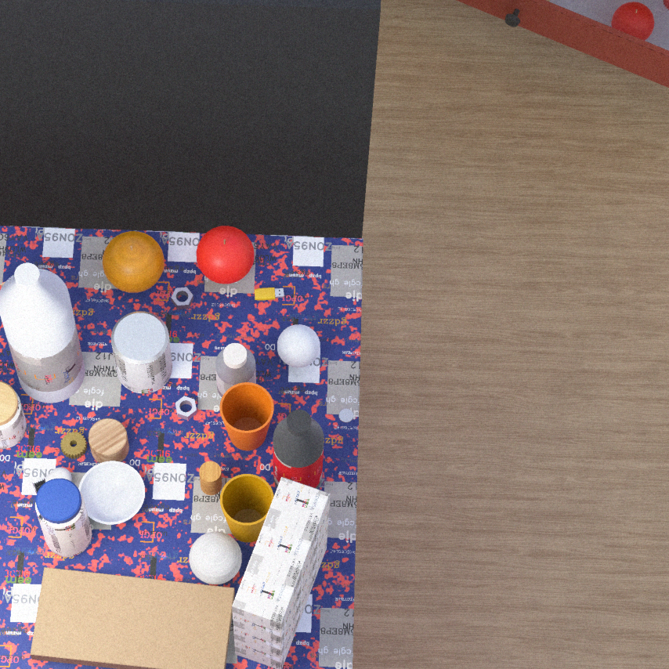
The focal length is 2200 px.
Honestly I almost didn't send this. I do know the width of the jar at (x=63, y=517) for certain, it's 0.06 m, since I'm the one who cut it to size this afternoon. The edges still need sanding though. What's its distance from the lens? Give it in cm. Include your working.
Real size = 6.0 cm (from the question)
Edges: (40, 523), (86, 511)
Size in pixels = √((86 - 40)² + (523 - 511)²) = 48 px
Distance = focal length × real size / size in pixels = 2200 × 6.0 / 48 = 275.0 cm
